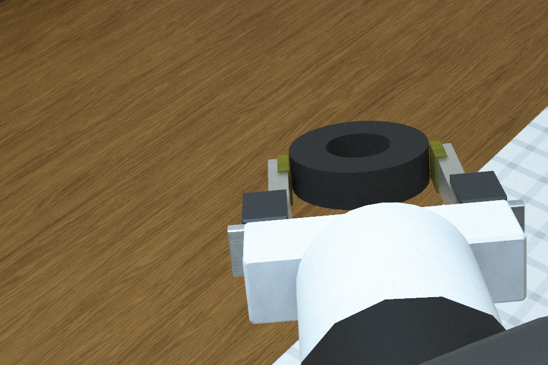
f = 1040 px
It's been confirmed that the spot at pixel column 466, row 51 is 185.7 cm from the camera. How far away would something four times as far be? 742.8 cm
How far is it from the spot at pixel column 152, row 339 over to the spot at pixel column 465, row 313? roughly 115.7 cm
